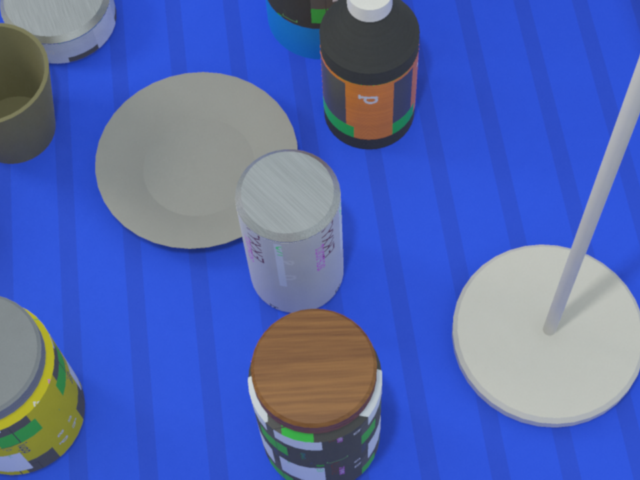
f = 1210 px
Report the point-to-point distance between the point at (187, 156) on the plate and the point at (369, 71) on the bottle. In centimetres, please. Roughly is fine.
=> 17 centimeters
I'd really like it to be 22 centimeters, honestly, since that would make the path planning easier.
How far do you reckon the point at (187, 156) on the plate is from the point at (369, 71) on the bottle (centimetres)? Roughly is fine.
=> 17 centimeters
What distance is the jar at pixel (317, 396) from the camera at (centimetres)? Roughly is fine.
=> 68 centimeters
